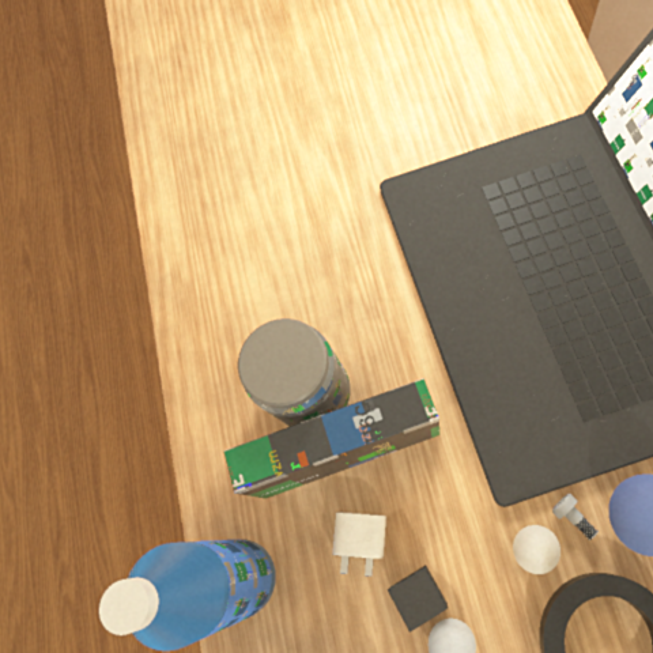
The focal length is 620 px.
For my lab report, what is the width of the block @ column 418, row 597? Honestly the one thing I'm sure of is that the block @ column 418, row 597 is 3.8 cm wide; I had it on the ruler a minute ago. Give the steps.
Actual span = 3.8 cm (given)
No estimate is needed, so the answer is 3.8 cm.
